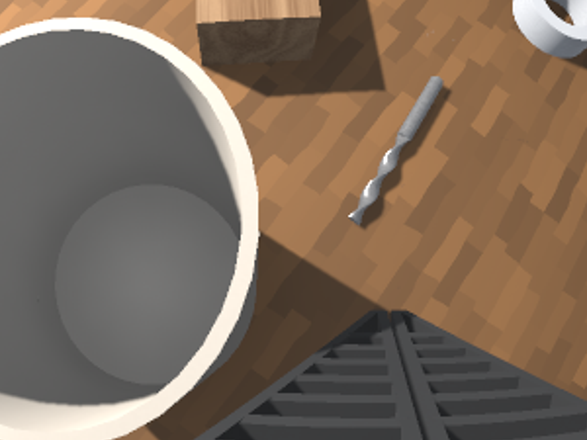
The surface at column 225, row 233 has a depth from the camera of 19 centimetres.
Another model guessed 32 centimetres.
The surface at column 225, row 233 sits 19 centimetres from the camera.
